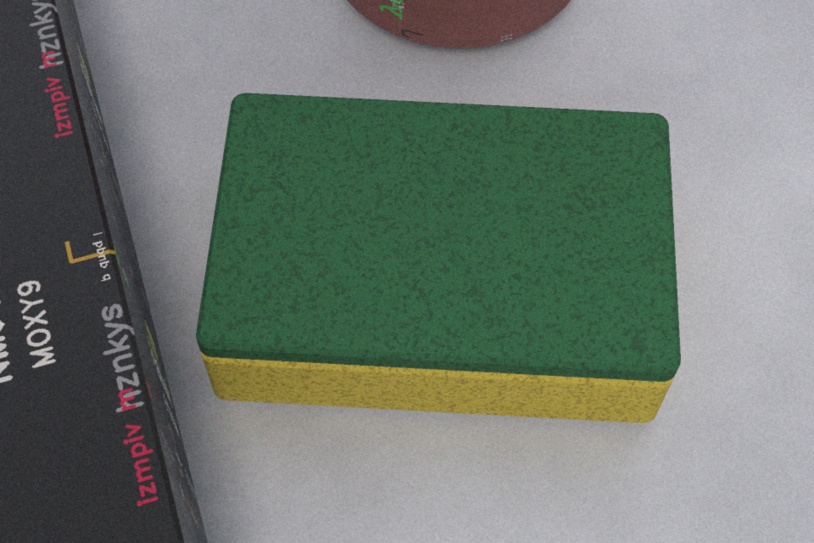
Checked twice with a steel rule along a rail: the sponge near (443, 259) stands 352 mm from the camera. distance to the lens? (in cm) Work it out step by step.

Depth = 35.2 cm (as stated)
Answer: 35.2 cm
